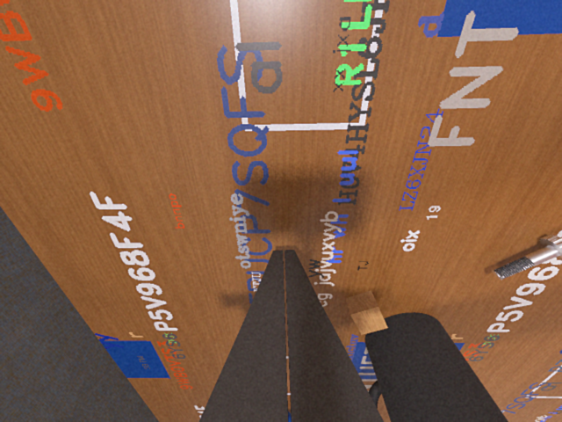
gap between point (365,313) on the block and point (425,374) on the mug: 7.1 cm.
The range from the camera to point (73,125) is 15.9 cm.
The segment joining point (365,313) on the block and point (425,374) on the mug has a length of 7.1 cm.
